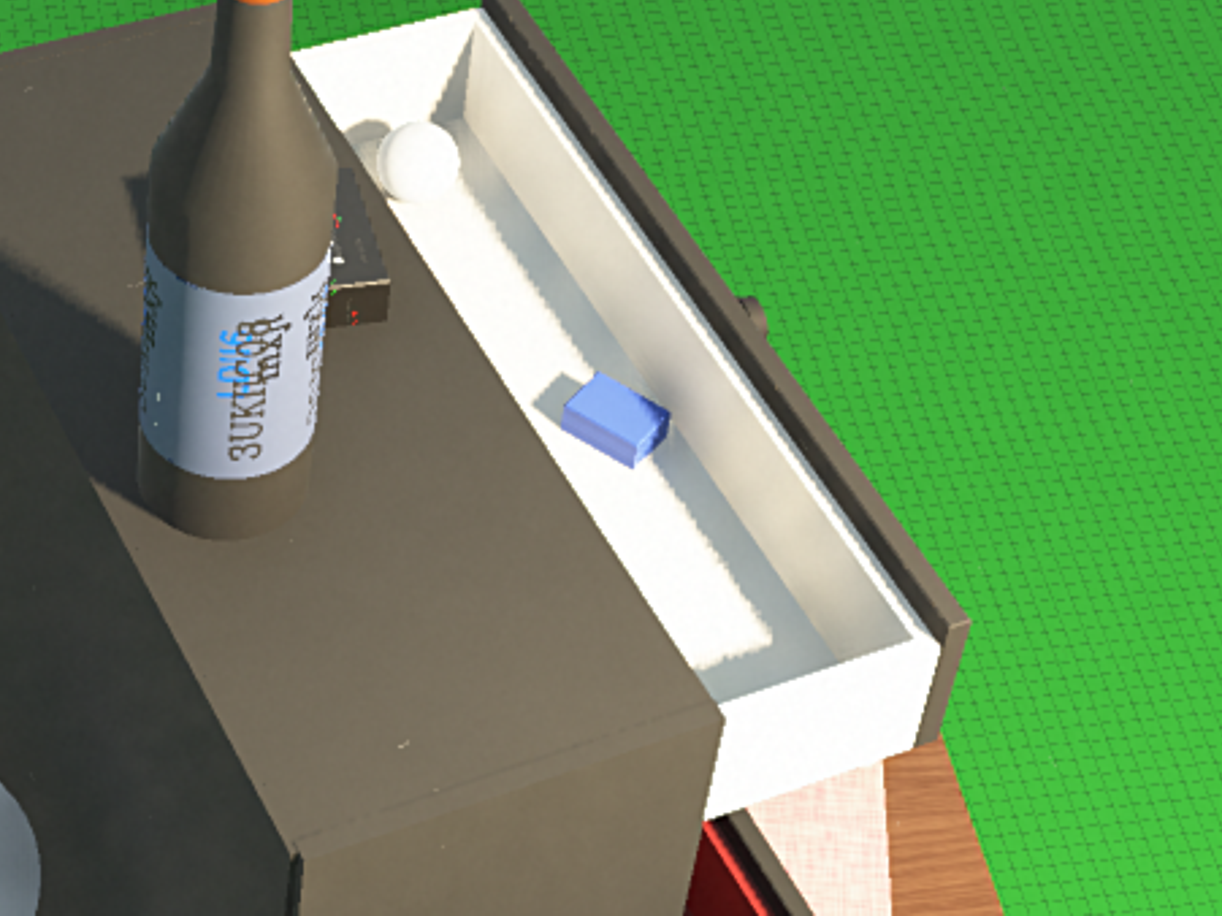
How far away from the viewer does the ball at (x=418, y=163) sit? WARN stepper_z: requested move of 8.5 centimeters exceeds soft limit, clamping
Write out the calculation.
Actual size ≈ 4.0 cm
Edges: (377, 162), (456, 162)
Size in the image = 456 − 377 = 79 px
Focal length ≈ 3560 px
Distance = focal length × actual size ÷ size in the image = 3560 × 4.0 ÷ 79 = 180.3 cm
